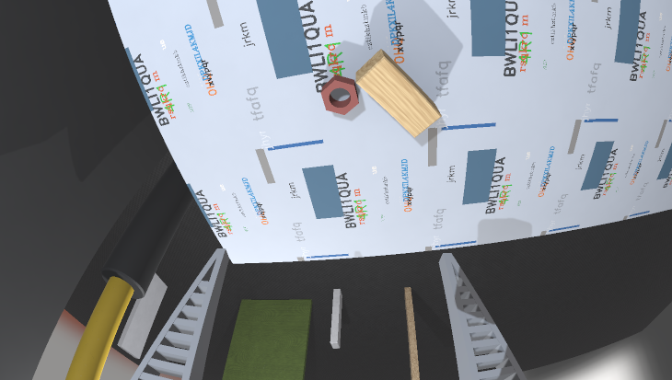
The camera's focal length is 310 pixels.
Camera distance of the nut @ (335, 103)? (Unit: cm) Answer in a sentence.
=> I'd estimate 23.6 centimetres.
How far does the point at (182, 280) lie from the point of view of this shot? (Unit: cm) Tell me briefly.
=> Looks like 207.3 centimetres.
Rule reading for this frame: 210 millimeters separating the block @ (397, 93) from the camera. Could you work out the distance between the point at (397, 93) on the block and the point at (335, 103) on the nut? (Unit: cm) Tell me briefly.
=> Straight line: 5.1 centimetres.
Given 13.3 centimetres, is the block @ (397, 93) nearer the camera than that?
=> No.
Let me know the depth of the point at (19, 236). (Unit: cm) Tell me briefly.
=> Depth: 30.2 centimetres.
